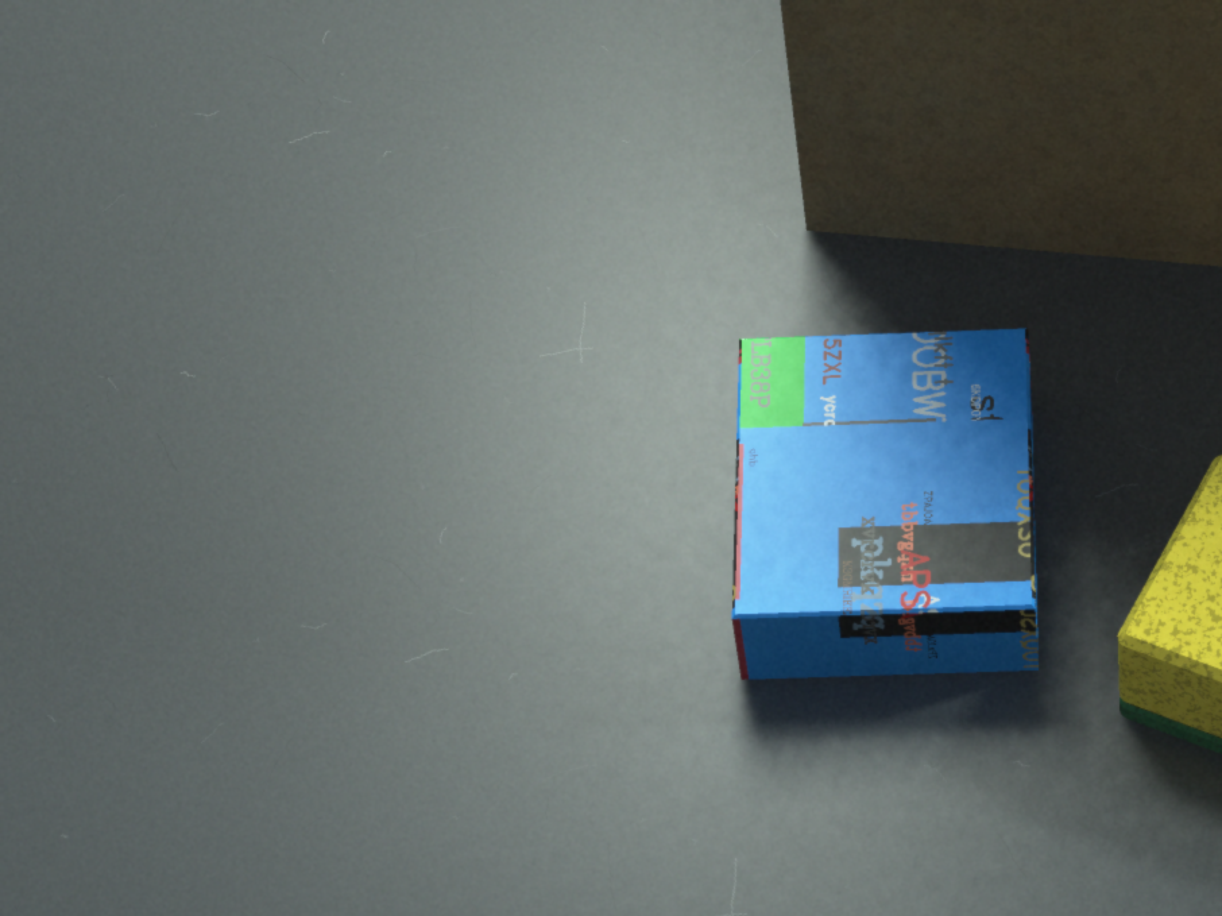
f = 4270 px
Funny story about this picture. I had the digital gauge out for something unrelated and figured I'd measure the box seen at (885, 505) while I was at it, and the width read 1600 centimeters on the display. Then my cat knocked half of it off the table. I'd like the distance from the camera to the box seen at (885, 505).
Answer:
About 102.5 centimeters
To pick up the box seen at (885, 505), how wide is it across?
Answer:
It looks closer to 7.2 centimeters, so I'd double-check that 1600 centimeters.
